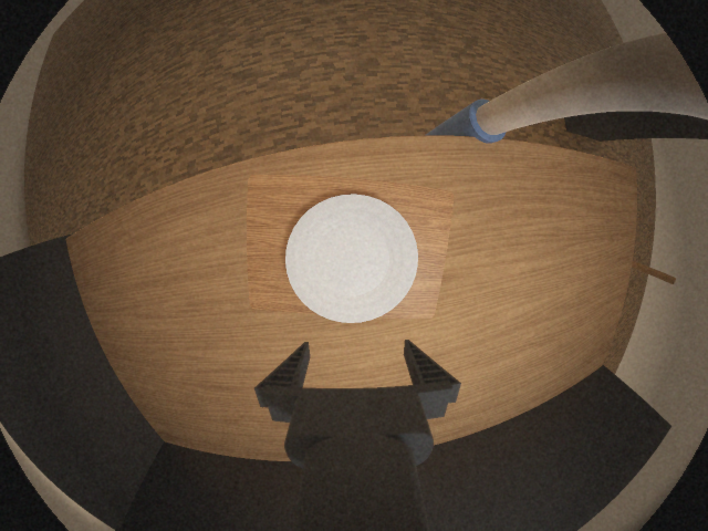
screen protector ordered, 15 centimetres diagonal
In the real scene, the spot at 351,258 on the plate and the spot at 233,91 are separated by 142 centimetres, point to point.
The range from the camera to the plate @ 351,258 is 43 centimetres.
